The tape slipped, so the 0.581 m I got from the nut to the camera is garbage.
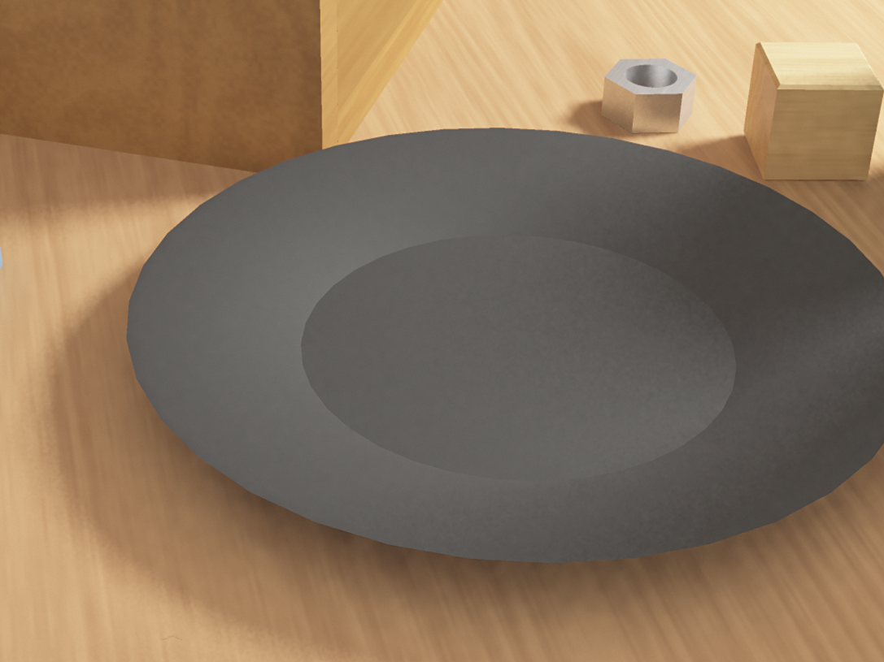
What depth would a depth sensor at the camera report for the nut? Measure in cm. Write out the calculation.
True span ≈ 2.8 cm
Endpoints: (604, 91), (693, 99)
Span in the image = √((693 − 604)² + (99 − 91)²) = 89 px
Focal length ≈ 1690 px
Distance = focal length × true span / span in the image = 1690 × 2.8 / 89 = 53.2 cm
